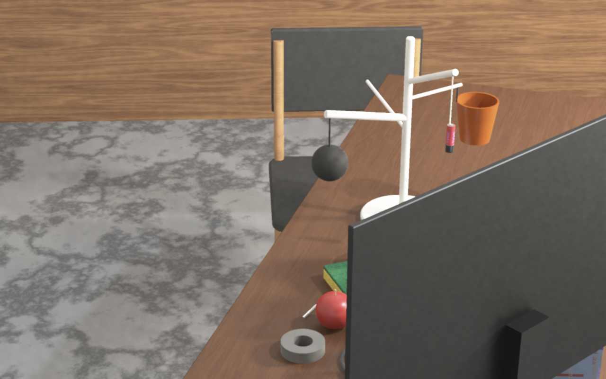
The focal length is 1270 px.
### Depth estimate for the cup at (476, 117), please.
Approximately 2.34 m.

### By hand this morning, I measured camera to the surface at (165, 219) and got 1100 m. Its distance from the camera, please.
About 4.31 m, going by the photo. Is 1100 m a typo?

